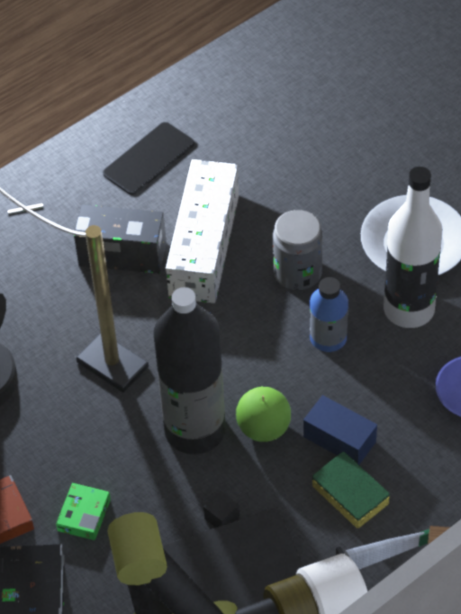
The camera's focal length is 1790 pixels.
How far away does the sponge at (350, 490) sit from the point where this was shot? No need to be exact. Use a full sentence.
In camera coordinates, the sponge at (350, 490) has a depth of 2.4 meters.
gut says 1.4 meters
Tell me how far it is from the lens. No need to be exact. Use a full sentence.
The sponge at (350, 490) sits 2.4 meters from the camera.
